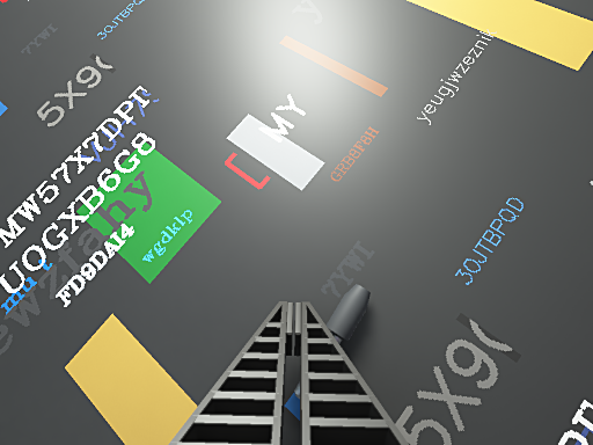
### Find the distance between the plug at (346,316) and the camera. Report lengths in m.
Depth: 0.14 m.

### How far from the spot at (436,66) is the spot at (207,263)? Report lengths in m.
0.16 m

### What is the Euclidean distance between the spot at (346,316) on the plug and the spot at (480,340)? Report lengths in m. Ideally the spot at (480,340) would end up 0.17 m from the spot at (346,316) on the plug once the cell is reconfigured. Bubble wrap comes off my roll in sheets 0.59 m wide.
I'd say 0.06 m.

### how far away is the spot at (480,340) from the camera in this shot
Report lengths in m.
That's 0.14 m.

